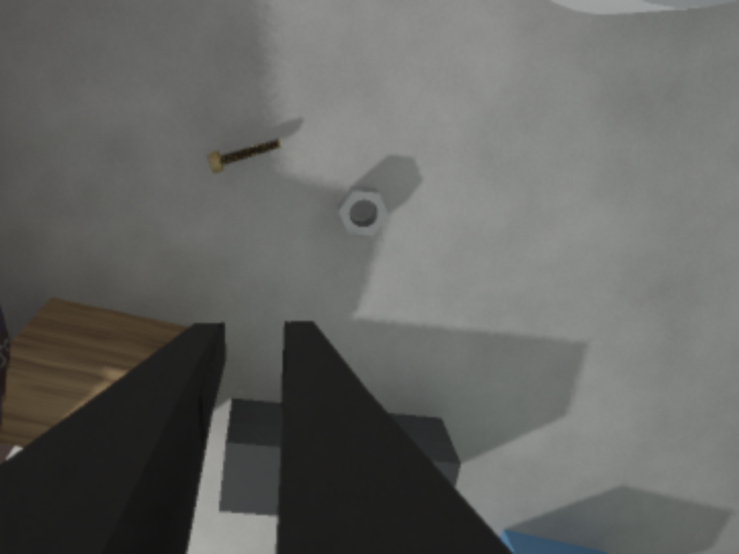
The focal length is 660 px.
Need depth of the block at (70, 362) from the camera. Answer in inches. 8 inches.
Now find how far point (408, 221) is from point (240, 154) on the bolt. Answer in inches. 3 inches.
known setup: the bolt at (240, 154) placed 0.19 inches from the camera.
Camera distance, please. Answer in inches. About 9 inches, going by the photo. Is 0.19 inches a typo?
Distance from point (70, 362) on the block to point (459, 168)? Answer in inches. 6 inches.
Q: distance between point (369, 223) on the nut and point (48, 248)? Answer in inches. 5 inches.
